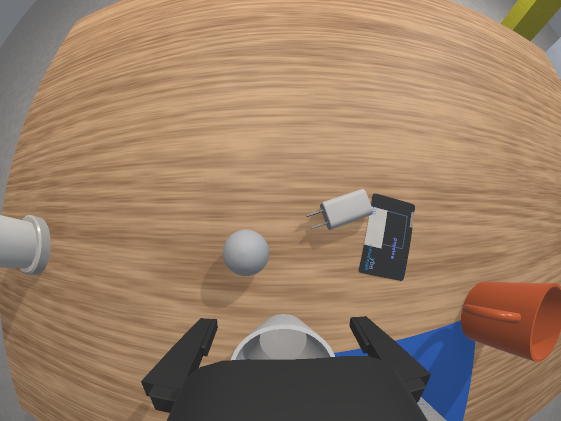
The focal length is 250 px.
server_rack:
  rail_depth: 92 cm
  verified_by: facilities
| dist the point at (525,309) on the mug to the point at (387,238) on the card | 16.7 cm |
